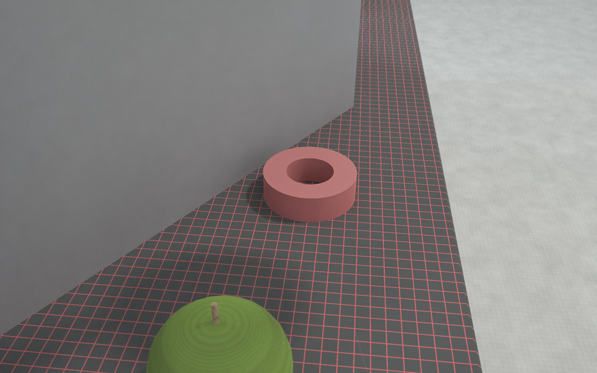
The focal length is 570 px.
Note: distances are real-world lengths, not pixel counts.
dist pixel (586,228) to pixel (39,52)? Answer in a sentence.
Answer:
A string stretched from pixel (586,228) to pixel (39,52) would measure 1450 mm.
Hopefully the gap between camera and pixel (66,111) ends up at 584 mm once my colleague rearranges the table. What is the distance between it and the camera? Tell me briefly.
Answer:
The depth at pixel (66,111) is 274 mm.
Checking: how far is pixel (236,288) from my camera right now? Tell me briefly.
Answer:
Along the camera's viewing axis, pixel (236,288) is 319 mm out.
